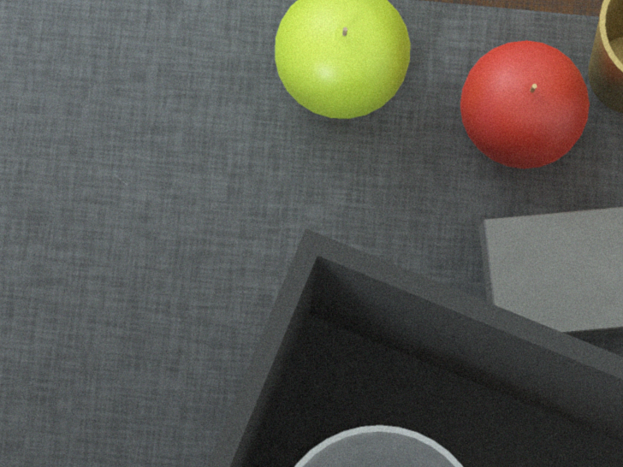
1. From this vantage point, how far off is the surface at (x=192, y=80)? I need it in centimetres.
about 112.4 cm
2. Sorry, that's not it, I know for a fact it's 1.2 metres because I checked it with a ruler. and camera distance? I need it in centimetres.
120 cm
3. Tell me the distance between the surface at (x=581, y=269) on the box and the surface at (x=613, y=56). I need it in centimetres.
about 13.6 cm
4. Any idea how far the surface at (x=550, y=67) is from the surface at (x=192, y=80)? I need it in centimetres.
about 22.3 cm
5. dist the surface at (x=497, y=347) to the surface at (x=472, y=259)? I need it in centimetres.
about 19 cm
